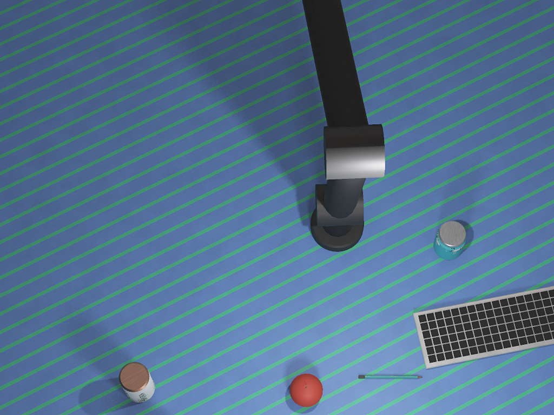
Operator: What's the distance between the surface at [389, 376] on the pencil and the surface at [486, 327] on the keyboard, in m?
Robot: Around 0.25m.
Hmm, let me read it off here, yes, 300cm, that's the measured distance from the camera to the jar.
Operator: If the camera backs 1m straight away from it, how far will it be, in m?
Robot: 4m.
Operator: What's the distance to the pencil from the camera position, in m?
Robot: Around 2.99m.
